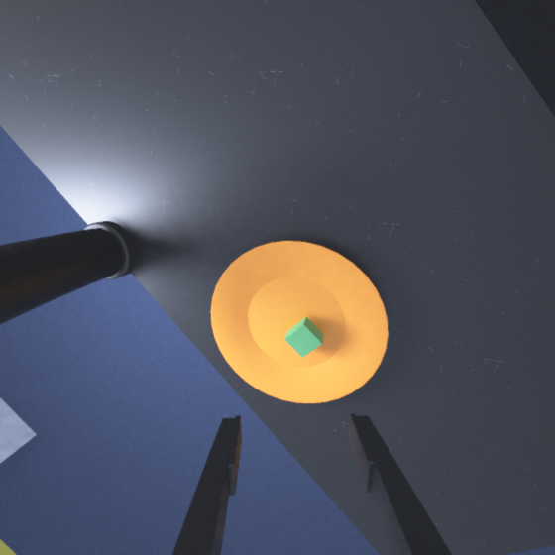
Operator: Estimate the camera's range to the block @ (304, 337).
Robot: approximately 374 millimeters
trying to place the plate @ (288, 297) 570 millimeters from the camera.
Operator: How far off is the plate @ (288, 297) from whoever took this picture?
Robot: approximately 389 millimeters
